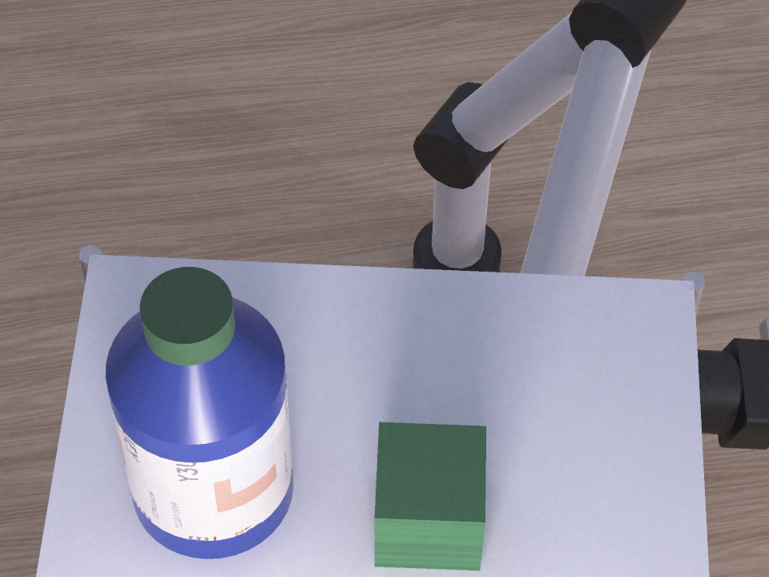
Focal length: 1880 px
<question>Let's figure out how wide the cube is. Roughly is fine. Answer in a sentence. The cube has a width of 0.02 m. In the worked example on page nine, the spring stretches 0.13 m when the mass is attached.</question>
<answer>Measured across, the cube comes to 0.02 m.</answer>
